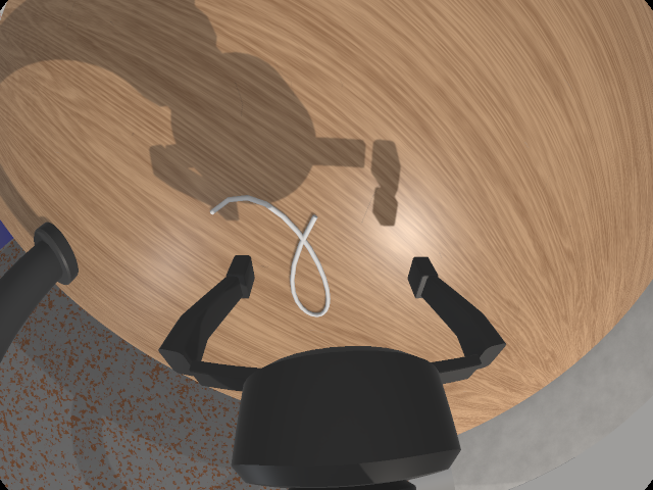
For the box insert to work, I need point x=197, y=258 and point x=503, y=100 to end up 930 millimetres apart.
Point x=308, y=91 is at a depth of 135 millimetres.
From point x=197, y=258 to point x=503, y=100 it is 279 millimetres.
